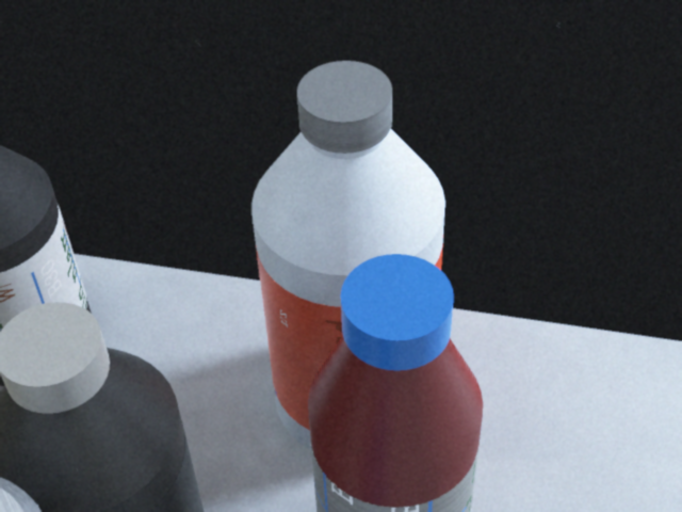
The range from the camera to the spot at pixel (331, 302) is 15 inches.
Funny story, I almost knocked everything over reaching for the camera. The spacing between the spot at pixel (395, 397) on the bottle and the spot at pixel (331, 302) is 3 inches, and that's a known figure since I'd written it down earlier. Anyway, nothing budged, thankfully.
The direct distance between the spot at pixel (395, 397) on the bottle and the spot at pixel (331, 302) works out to 3 inches.
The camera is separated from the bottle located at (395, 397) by 11 inches.
